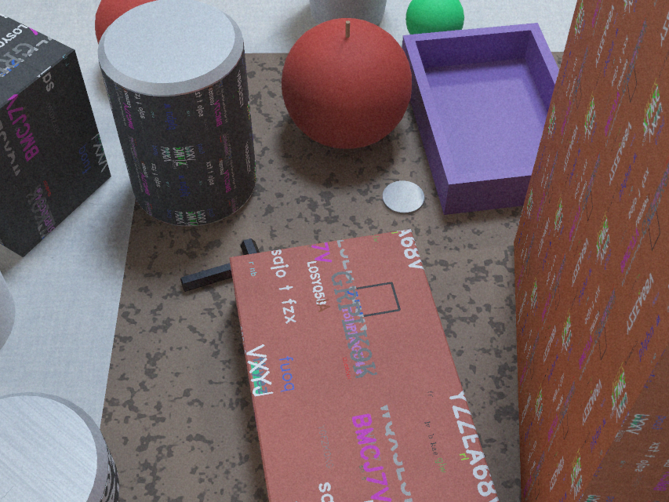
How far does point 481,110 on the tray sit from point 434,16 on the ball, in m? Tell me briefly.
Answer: I get 0.071 meters.
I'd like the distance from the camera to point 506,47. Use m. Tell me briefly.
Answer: Looks like 0.603 meters.
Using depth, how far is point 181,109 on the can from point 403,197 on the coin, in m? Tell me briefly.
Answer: About 0.152 meters.
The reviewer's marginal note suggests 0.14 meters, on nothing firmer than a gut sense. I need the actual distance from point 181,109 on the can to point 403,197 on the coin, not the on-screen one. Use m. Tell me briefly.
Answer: My estimate is 0.152 meters.
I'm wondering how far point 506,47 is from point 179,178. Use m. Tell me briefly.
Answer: ~0.25 meters
